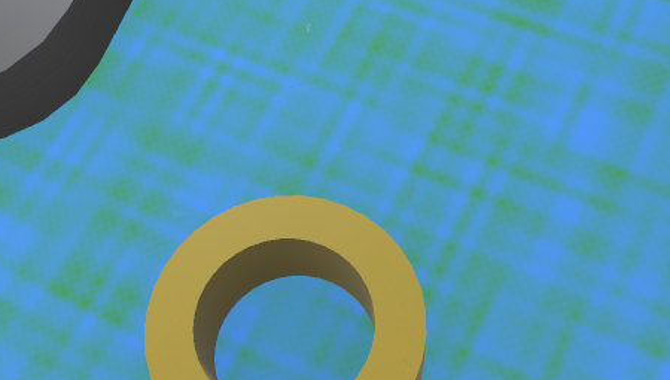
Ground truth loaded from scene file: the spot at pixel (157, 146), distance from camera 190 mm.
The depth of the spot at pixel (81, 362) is 169 mm.
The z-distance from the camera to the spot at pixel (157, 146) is 190 mm.
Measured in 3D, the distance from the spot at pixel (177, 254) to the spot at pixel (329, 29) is 71 mm.
